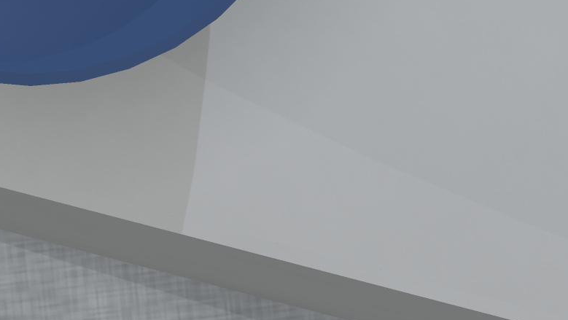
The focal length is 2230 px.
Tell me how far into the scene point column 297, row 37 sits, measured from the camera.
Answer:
Estimated at 57.4 cm.
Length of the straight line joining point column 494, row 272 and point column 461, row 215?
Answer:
Looks like 1.7 cm.
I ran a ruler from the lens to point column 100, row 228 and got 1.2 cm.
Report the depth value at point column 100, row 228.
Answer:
I think there's been a mix-up: it looks like 67.8 cm, not 1.2 cm.
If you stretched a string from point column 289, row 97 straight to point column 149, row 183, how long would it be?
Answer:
I get 4.2 cm.
